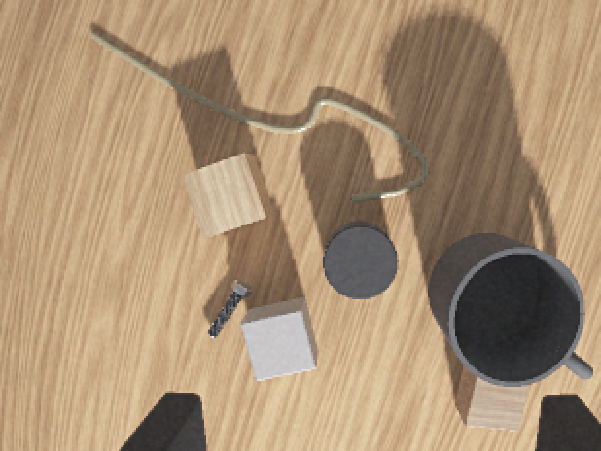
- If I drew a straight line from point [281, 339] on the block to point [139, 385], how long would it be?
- That's roughly 12.6 cm.
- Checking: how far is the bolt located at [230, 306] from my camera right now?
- The depth is 37.9 cm.
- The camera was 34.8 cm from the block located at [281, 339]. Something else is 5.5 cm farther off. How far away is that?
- That comes to 40.3 cm.
